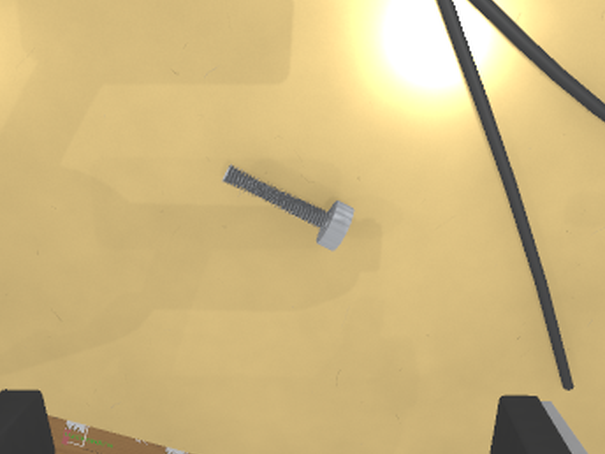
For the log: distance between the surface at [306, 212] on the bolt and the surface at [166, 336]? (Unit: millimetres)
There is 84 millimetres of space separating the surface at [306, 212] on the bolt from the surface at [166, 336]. 84 millimetres
